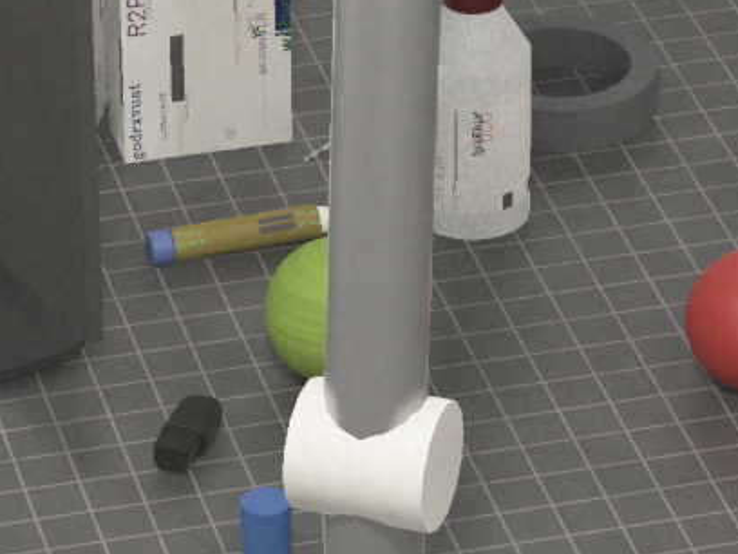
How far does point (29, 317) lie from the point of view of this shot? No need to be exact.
around 9 ft
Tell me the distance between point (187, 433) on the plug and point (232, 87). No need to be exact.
around 1 ft
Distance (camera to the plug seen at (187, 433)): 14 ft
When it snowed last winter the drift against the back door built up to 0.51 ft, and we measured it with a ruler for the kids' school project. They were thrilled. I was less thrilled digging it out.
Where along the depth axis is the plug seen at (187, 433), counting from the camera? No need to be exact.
14 ft
